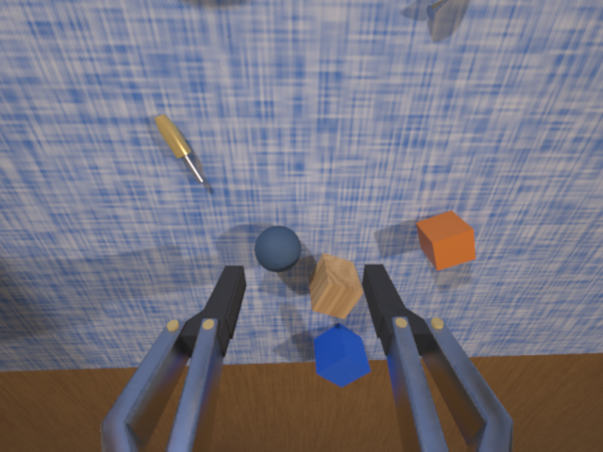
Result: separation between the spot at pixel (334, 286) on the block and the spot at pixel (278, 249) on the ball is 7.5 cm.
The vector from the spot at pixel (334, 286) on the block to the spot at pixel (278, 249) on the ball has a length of 7.5 cm.
